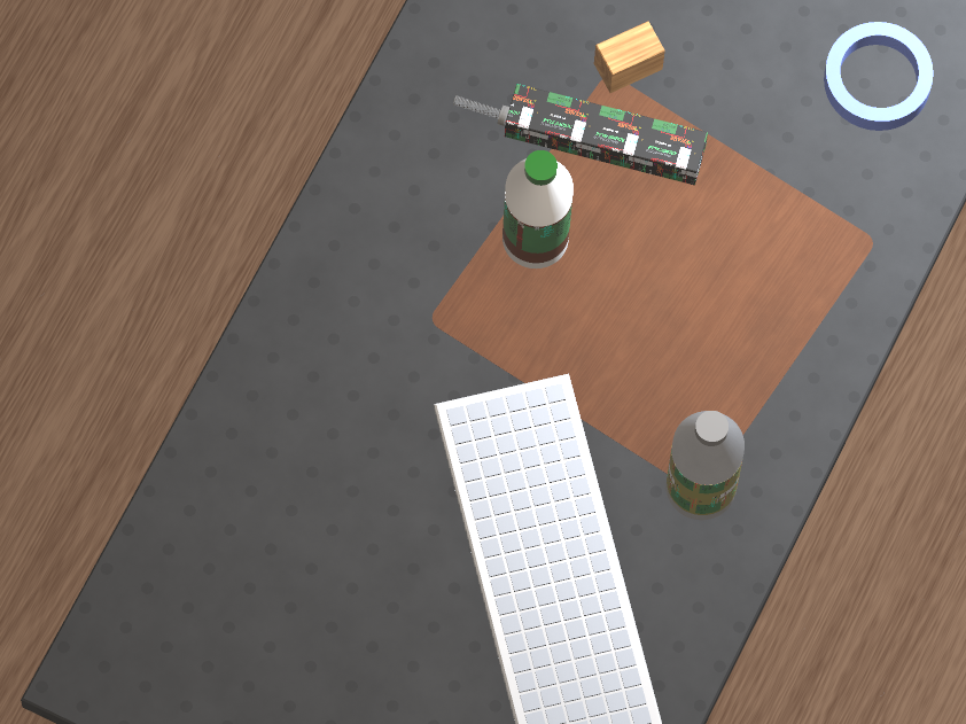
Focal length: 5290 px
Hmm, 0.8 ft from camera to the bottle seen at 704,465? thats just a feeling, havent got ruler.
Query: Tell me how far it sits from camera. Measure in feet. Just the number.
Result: 15.8
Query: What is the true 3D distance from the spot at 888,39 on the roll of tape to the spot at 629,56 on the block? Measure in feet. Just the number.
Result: 0.8
